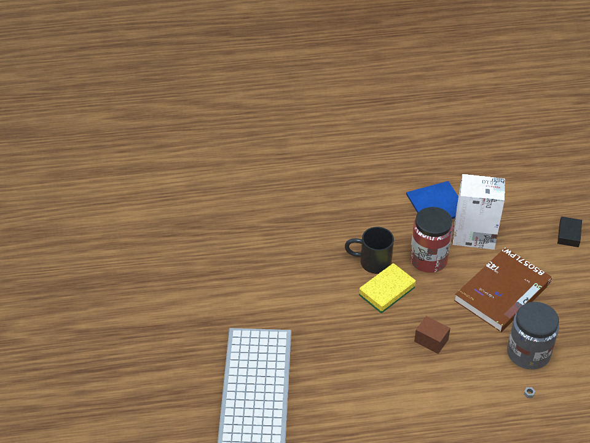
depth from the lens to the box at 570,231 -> 2.42 meters or so.
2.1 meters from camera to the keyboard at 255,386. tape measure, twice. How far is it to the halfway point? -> It works out to 1.05 meters.
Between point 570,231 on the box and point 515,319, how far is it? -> I get 0.36 meters.
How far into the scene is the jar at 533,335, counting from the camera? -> It's 2.06 meters away.
